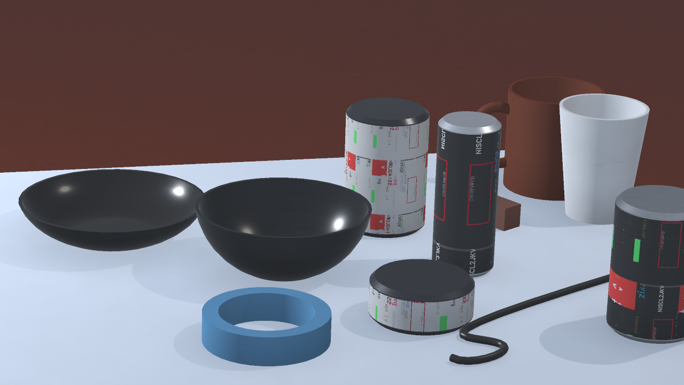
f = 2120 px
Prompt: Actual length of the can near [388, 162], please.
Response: approximately 0.13 m

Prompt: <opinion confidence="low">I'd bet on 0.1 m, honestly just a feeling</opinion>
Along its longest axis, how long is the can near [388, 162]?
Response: approximately 0.13 m

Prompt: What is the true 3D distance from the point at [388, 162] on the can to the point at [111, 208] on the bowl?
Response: approximately 0.26 m

